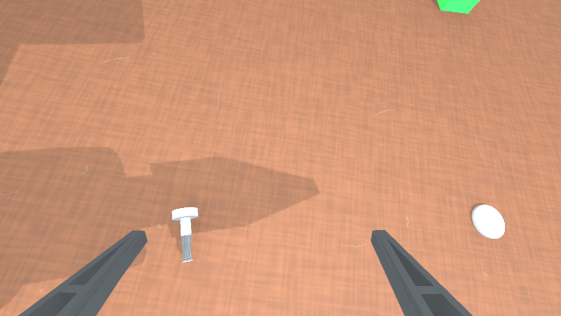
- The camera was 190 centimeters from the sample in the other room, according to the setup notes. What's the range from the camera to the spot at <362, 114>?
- 16.4 centimeters
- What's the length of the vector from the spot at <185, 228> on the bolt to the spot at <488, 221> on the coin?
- 17.4 centimeters
